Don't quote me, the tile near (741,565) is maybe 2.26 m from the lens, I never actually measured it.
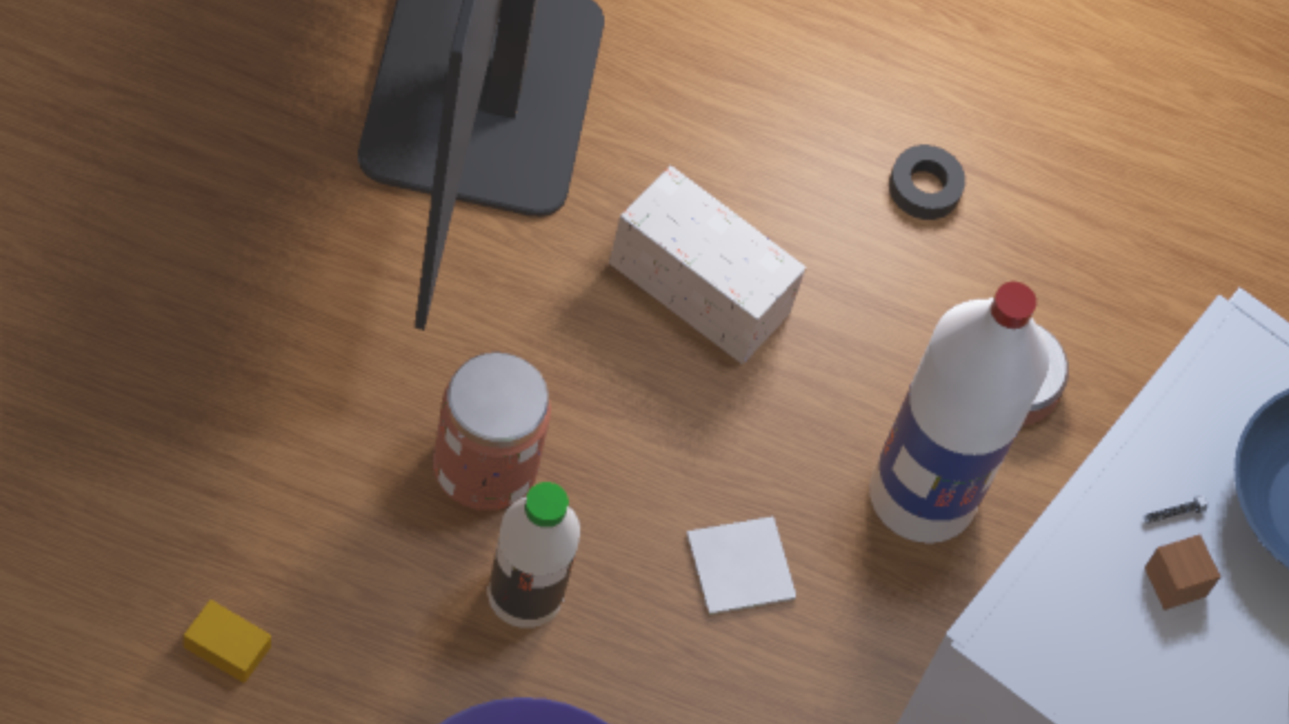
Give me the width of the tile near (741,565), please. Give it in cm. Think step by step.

Distance from the camera ≈ 232.9 cm
Edge pixels: (699, 573), (784, 557)
Span in pixels = √((784 - 699)² + (573 - 557)²) = 86 px
Focal length ≈ 3030 px
Actual span = distance from the camera × span in pixels / focal length = 232.9 × 86 / 3030 = 6.6 cm
